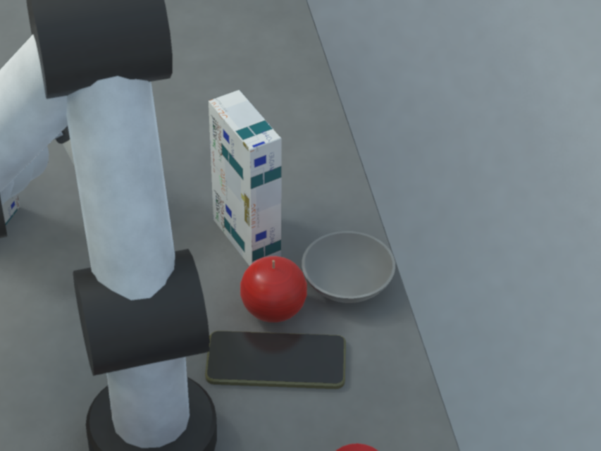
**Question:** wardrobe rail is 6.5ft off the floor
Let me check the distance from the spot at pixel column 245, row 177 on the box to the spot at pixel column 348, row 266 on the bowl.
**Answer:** ~0.6ft

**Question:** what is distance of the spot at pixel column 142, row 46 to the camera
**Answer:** ~4ft

